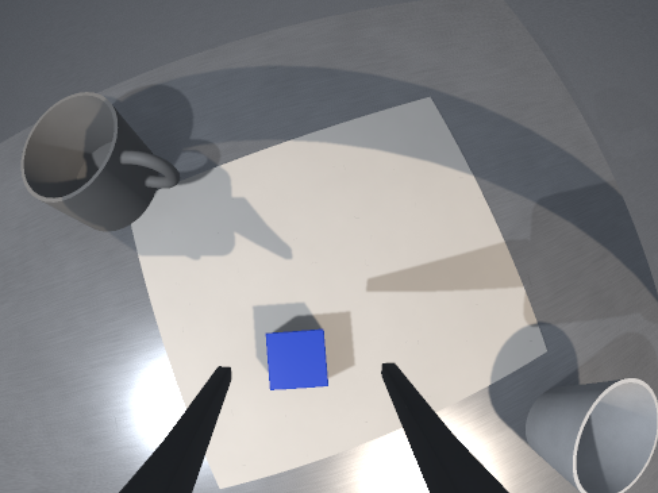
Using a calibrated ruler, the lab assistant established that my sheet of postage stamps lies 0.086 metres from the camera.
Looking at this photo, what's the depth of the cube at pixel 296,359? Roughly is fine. 0.25 metres.
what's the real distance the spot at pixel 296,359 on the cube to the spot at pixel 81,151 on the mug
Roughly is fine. 0.26 metres.
